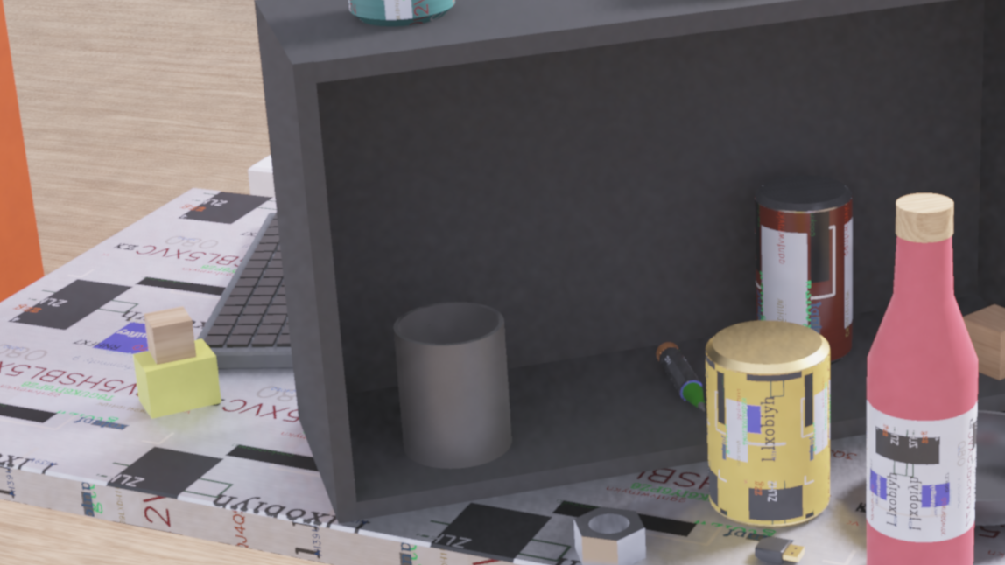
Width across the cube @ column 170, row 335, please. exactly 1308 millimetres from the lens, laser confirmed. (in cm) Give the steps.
Distance ≈ 130.8 cm (as stated)
Edge pixels: (147, 339), (193, 331)
Span in pixels = sqrt((193 - 147)^2 + (339 - 331)^2) = 47 px
Focal length ≈ 2110 px
Real span = distance * span in pixels / focal length = 130.8 * 47 / 2110 = 2.9 cm
